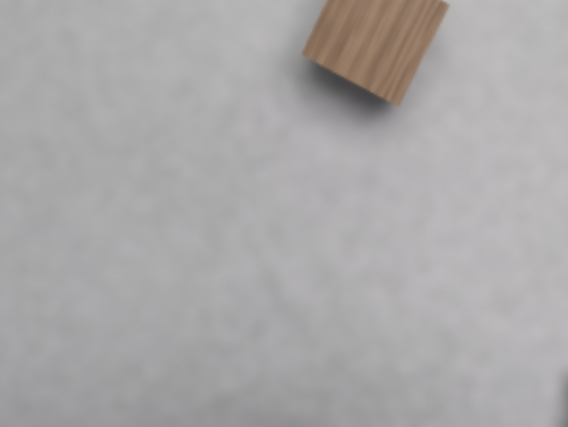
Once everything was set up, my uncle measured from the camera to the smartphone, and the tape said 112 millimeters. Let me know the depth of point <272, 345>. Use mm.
approx. 217 millimeters
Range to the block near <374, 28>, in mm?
approx. 177 millimeters
